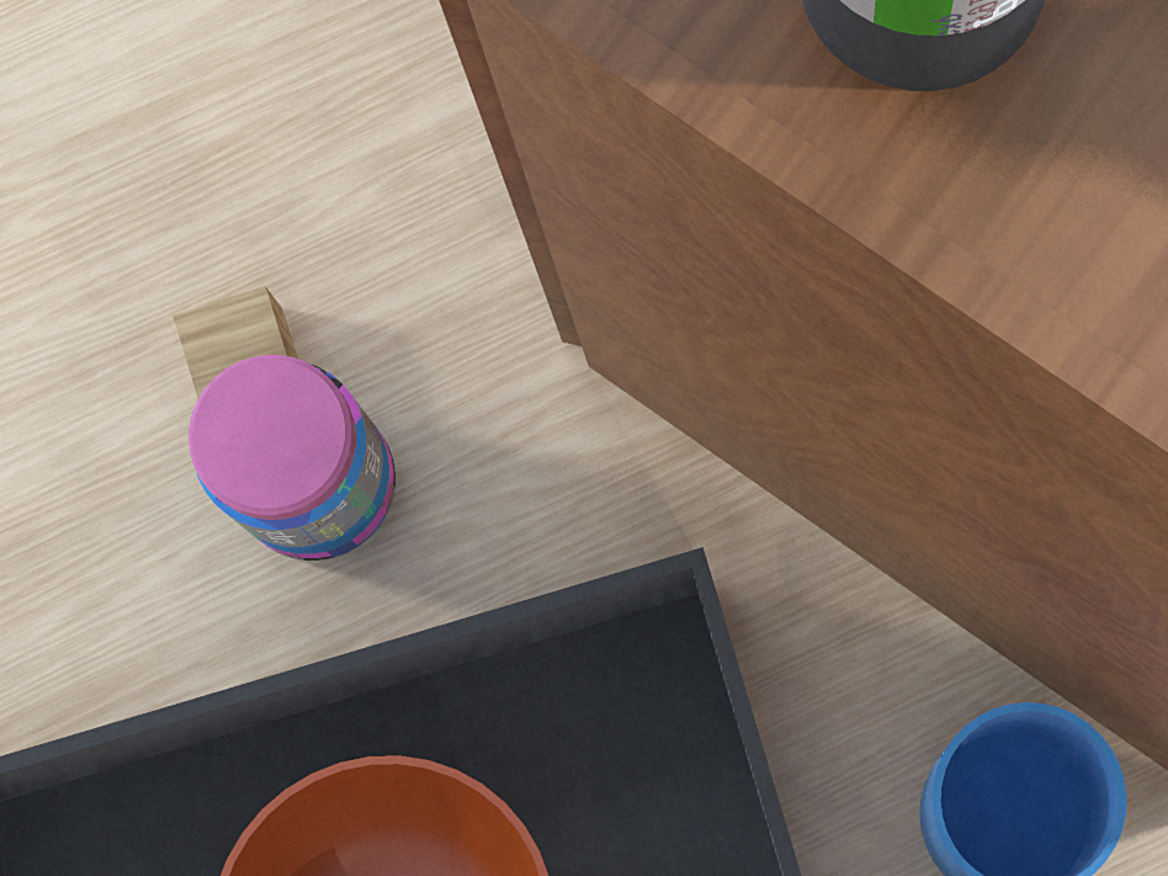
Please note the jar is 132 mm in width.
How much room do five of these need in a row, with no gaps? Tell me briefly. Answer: That would be 660 mm.
